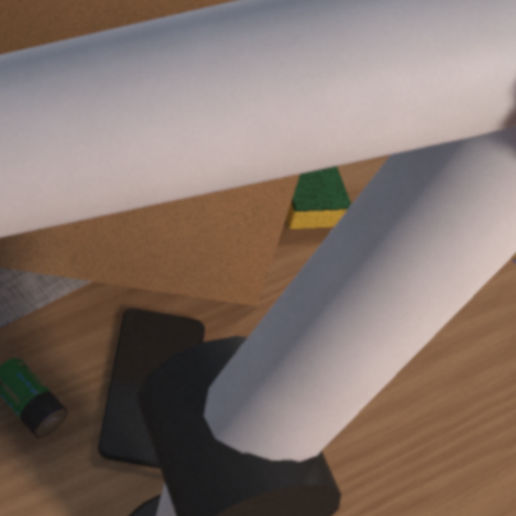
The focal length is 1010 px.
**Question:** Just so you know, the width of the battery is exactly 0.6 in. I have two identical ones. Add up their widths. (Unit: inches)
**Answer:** 1.2 in.

